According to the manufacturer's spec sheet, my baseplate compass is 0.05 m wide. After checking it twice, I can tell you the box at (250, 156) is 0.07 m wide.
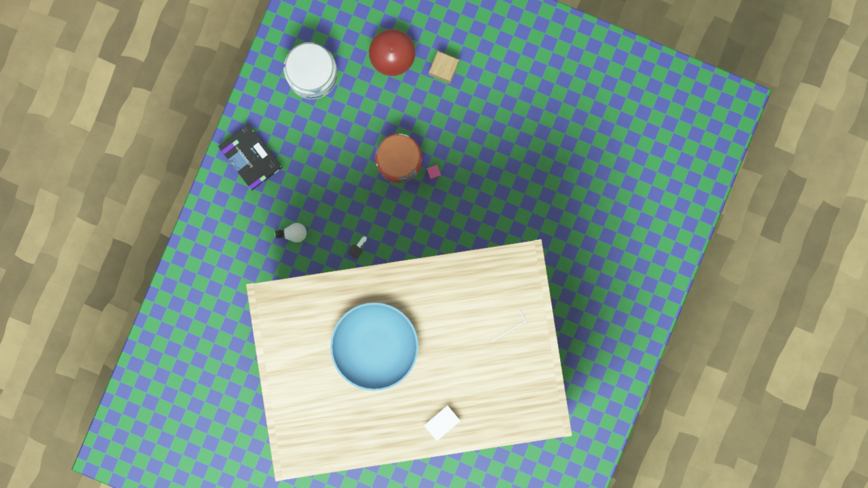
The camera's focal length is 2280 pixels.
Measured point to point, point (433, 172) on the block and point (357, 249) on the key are 0.2 m apart.
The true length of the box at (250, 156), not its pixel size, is 0.1 m.
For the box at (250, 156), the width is 0.07 m.
